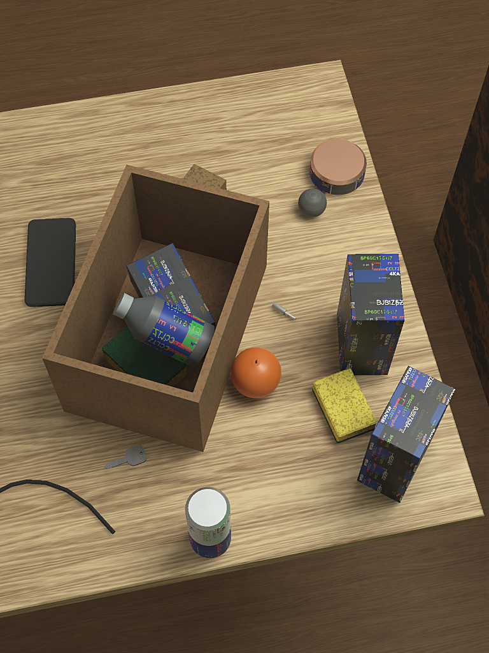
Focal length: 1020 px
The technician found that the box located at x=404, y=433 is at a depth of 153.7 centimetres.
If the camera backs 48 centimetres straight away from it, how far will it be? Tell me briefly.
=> That would be 201.7 centimetres.
